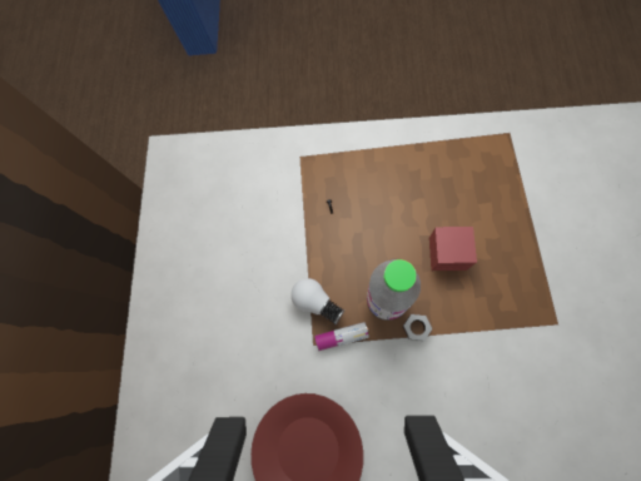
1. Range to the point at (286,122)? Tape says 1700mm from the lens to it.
1700mm.
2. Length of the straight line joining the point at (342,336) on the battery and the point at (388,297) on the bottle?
132mm.
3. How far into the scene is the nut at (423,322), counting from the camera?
509mm.
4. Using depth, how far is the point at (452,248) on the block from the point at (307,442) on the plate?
306mm.
